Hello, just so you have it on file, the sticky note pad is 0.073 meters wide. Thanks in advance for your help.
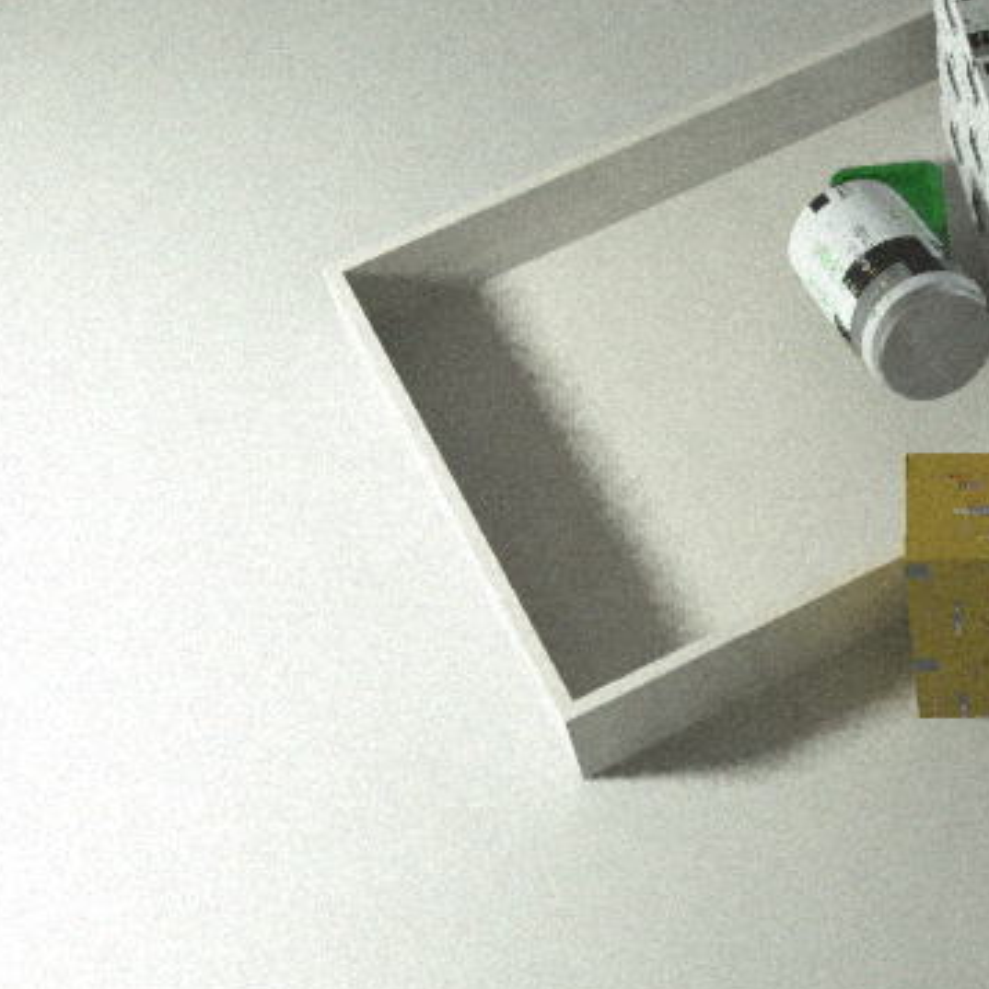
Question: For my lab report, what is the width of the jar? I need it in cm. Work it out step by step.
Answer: Depth ≈ 166.9 cm
Opposite edges: (837, 330), (946, 249)
Apparent span = √((946 - 837)² + (330 - 249)²) = 136 px
Focal length ≈ 2600 px
Actual span = depth × apparent span / focal length = 166.9 × 136 / 2600 = 8.7 cm
